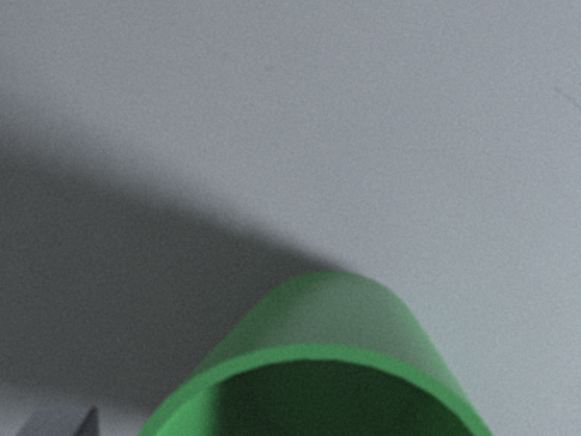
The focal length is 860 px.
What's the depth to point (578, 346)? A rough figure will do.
roughly 10 in
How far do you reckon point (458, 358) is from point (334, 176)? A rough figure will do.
roughly 3 in
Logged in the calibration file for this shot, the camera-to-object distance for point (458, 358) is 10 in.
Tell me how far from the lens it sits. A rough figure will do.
10 in
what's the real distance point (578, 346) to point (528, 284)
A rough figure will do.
roughly 1 in
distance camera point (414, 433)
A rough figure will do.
roughly 9 in
